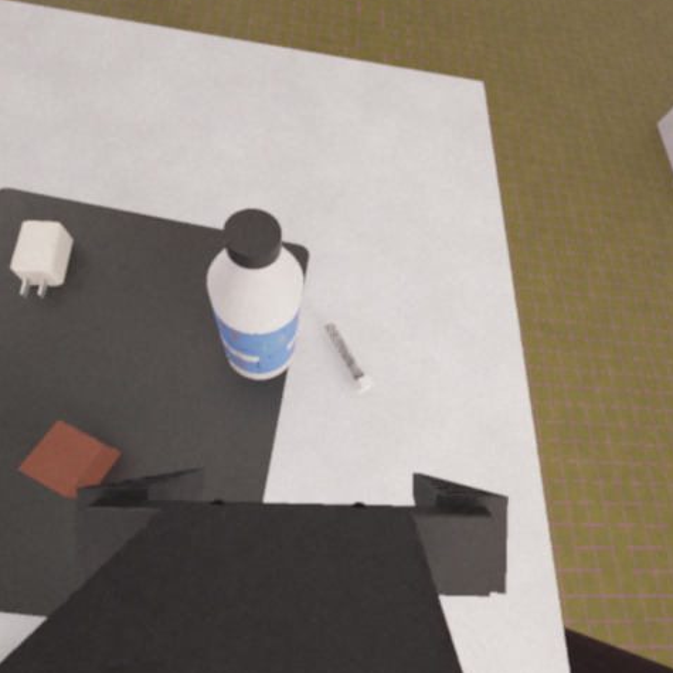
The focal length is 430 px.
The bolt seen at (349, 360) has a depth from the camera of 0.37 meters.
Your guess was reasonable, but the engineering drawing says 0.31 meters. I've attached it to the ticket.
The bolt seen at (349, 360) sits 0.31 meters from the camera.
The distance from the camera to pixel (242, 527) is 0.08 meters.
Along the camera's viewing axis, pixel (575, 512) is 0.96 meters out.
